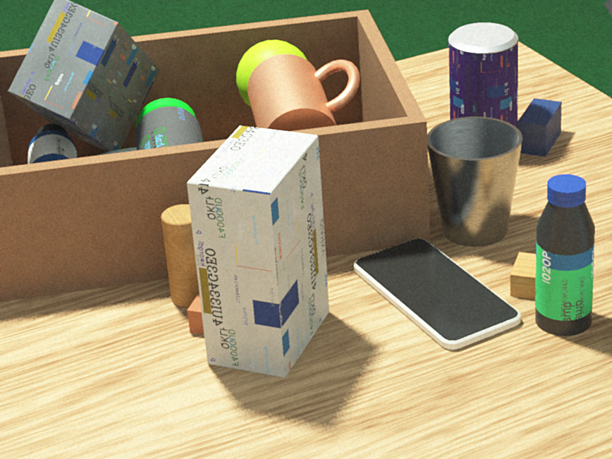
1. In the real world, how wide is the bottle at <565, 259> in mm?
45
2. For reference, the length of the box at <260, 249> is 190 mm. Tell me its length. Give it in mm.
190
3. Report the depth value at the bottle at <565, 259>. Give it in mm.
1156
